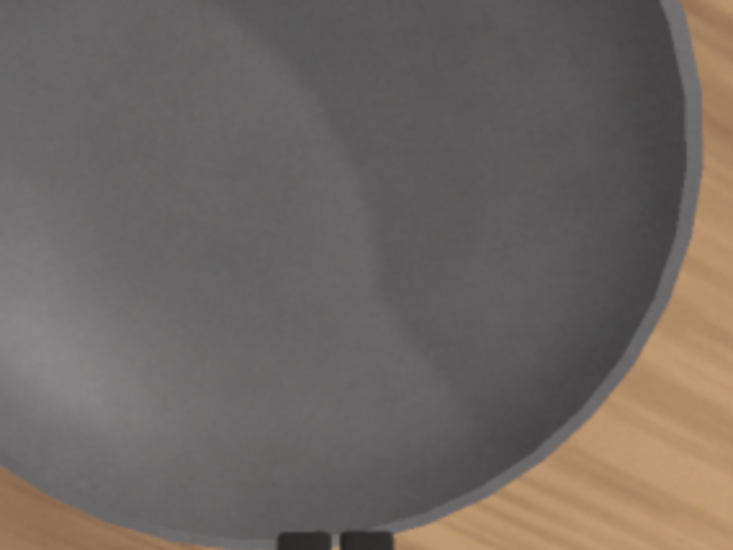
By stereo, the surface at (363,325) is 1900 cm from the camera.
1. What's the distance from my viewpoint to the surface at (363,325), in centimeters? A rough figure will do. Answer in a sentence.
About 21 cm, going by the photo. Is 1900 cm a typo?
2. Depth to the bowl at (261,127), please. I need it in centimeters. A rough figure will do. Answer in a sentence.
It's about 19 cm away.
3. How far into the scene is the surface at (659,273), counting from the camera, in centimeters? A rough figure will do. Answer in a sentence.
The camera is 17 cm from the surface at (659,273).
